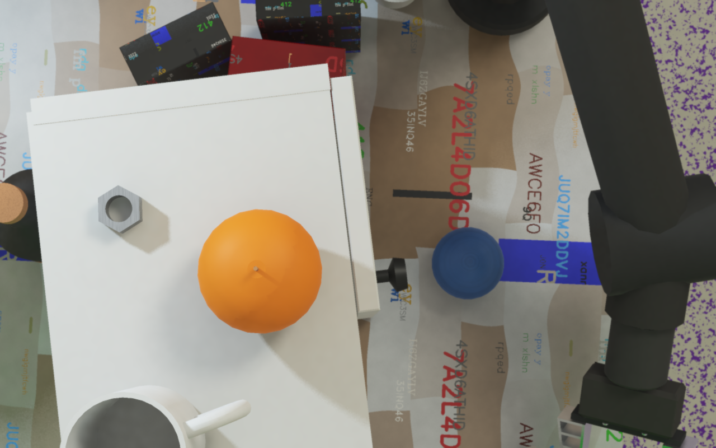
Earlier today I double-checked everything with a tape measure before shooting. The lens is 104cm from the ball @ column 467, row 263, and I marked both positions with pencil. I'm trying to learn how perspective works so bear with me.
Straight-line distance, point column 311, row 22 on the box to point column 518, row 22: 17cm.
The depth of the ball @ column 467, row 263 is 104cm.
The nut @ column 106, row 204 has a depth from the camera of 72cm.
